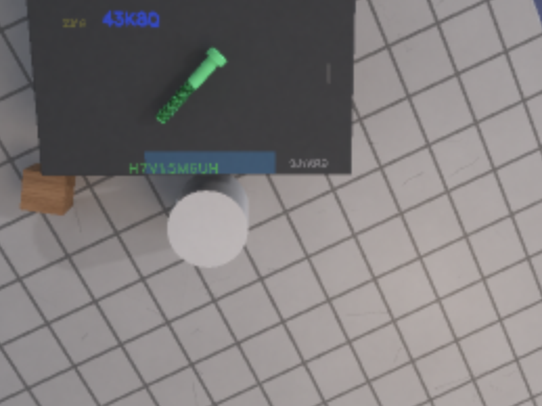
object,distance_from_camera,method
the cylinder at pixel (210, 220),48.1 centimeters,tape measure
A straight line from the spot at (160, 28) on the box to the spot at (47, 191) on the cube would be 16.3 centimeters long.
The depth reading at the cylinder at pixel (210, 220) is 48.1 centimeters.
